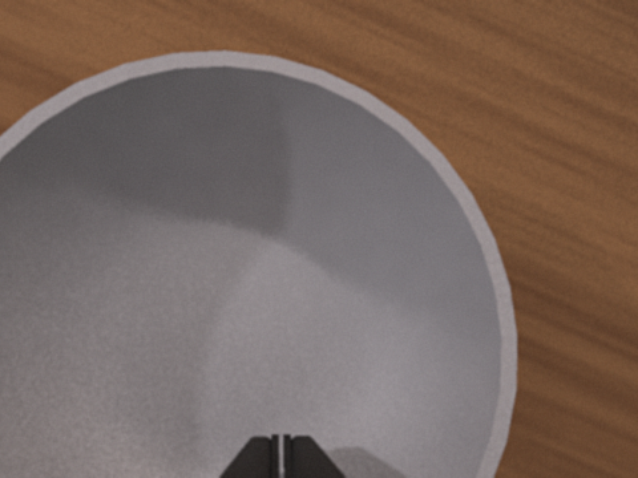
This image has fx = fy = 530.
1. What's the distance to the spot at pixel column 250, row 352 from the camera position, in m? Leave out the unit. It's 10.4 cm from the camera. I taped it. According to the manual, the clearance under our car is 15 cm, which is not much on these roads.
0.104
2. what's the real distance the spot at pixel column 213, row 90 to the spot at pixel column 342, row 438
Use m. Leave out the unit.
0.068
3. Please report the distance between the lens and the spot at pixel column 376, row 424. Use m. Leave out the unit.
0.101
